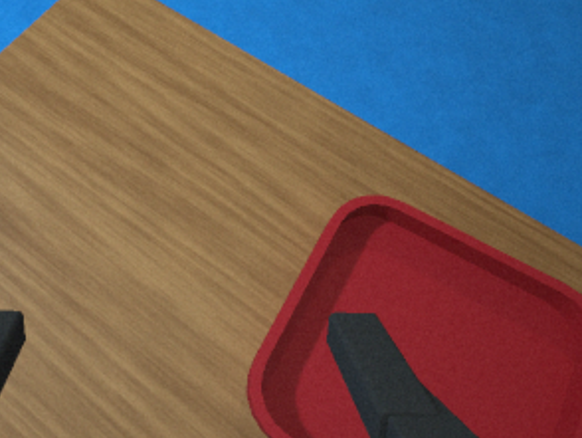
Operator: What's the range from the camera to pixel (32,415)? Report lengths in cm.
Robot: About 35.5 cm
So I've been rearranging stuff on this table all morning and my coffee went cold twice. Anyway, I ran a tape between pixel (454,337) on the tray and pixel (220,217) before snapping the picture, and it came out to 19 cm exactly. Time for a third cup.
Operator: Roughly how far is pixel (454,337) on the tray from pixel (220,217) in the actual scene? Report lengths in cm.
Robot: 19 cm
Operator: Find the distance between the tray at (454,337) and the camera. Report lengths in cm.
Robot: About 42.3 cm
